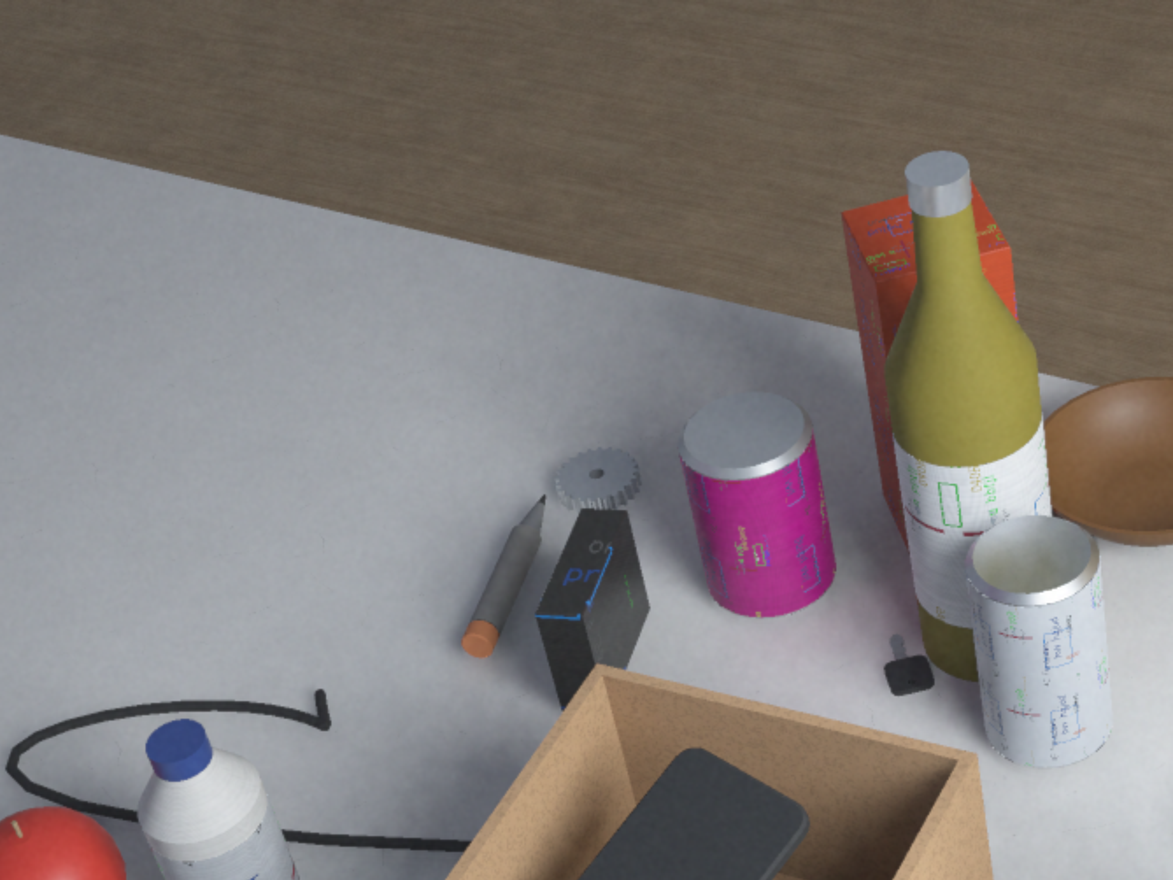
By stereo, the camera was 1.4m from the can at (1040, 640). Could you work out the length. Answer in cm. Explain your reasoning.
Depth = 140.0 cm (from the question)
Opposite edges: (1028, 515), (1051, 767)
Apparent span = √((1051 − 1028)² + (767 − 515)²) = 253 px
Focal length ≈ 2560 px
Actual span = depth × apparent span / focal length = 140.0 × 253 / 2560 = 13.8 cm
